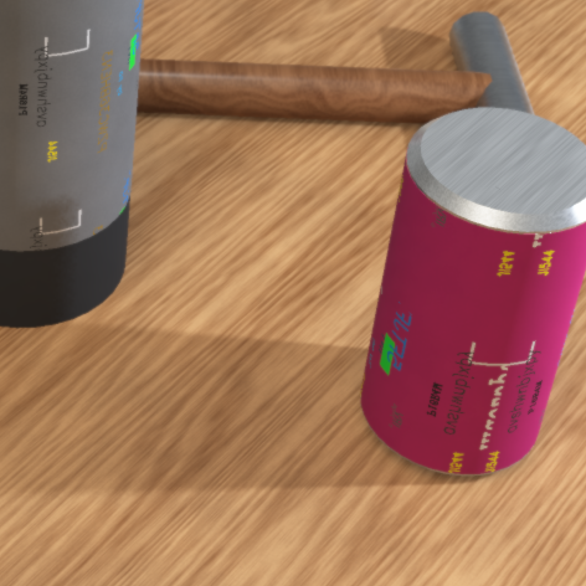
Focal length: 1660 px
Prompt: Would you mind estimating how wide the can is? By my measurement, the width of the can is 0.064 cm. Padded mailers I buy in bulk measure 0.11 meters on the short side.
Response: I think there's been a mix-up: it looks like 0.064 meters, not 0.064 cm.

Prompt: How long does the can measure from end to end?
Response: Estimated 0.132 meters.

